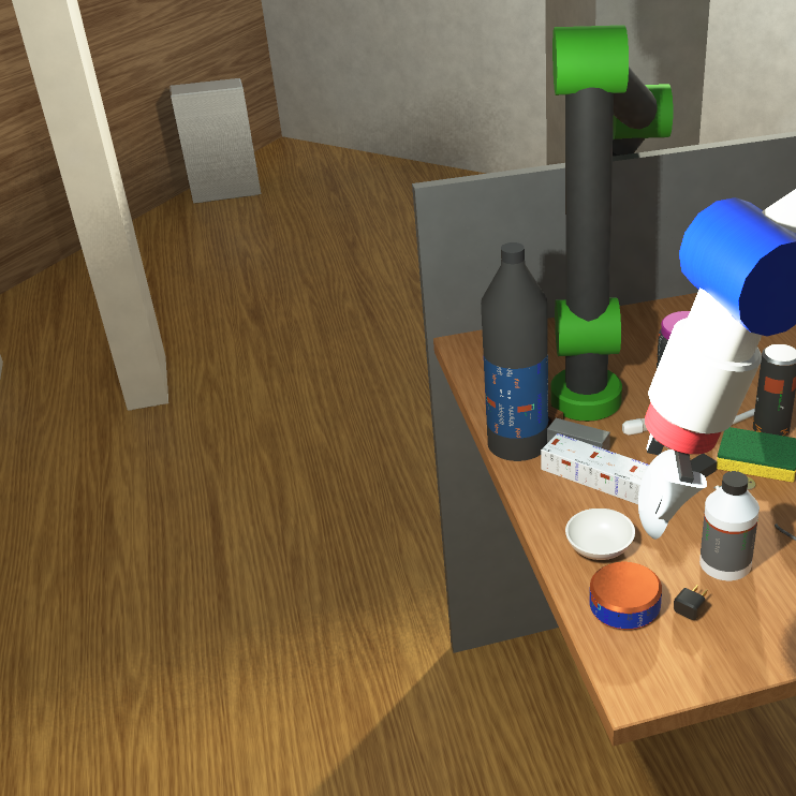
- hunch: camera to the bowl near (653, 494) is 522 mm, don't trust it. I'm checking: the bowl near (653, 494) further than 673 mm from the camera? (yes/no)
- yes
